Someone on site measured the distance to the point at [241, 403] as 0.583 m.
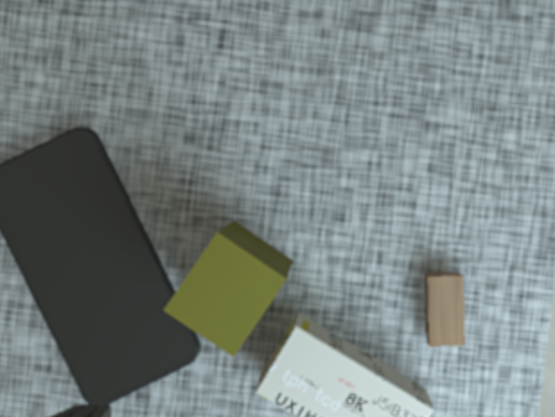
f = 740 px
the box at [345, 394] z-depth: 0.529 m
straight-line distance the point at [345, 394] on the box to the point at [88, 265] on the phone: 0.212 m
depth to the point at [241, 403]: 0.583 m
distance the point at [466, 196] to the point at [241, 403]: 0.232 m
